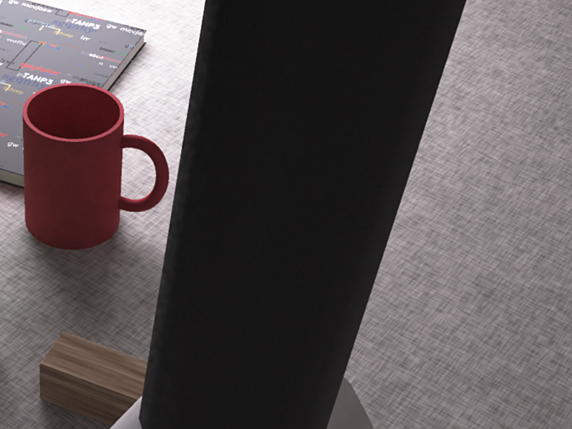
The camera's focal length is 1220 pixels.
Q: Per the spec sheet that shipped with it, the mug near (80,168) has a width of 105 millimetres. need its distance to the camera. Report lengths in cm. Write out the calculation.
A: Real size = 10.5 cm (your figure)
Opposite edges: (23, 167), (167, 164)
Size in the image = sqrt((167 - 23)^2 + (167 - 164)^2) = 144 px
Depth = focal length * real size / size in the image = 1220 * 10.5 / 144 = 89.0 cm
